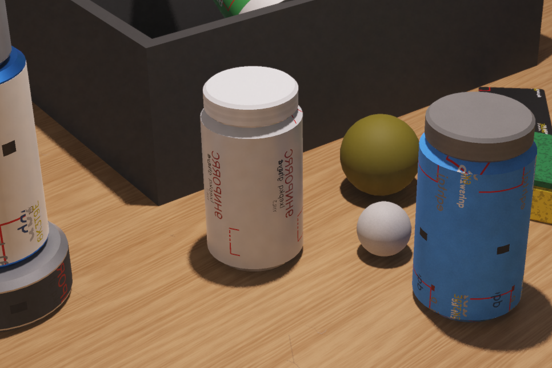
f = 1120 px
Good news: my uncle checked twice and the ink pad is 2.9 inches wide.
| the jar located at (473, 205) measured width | 2.5 inches |
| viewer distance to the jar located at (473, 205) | 24.2 inches |
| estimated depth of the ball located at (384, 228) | 27.6 inches |
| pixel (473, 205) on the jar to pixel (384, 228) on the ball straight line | 3.8 inches |
